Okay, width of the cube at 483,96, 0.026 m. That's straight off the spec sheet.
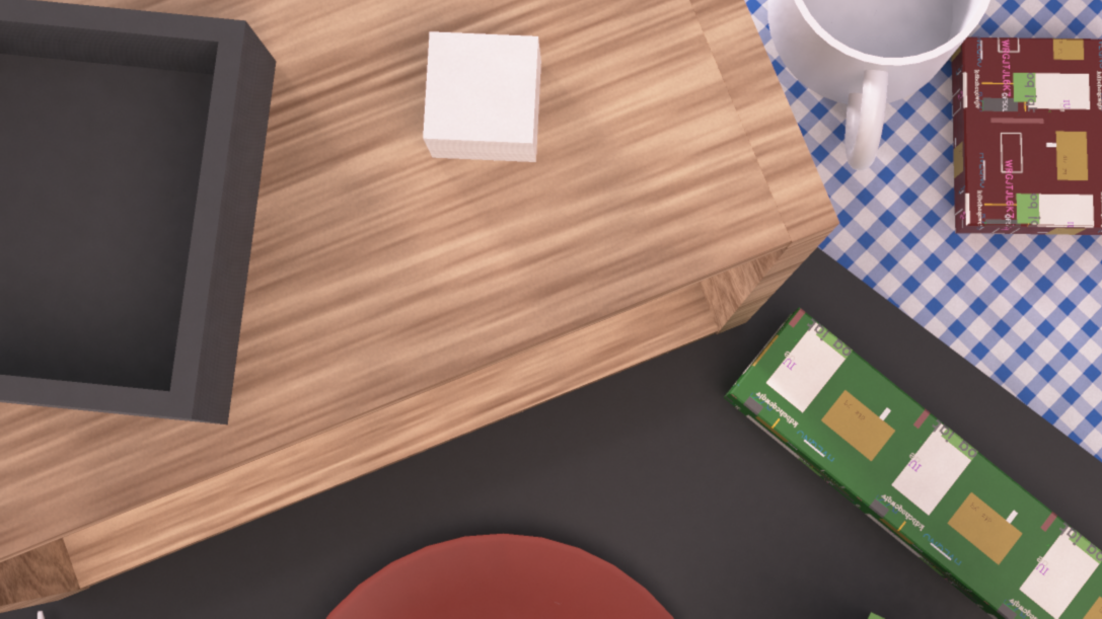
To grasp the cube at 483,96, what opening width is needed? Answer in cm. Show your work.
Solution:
Physical size ≈ 2.6 cm (your figure)
Answer: 2.6 cm
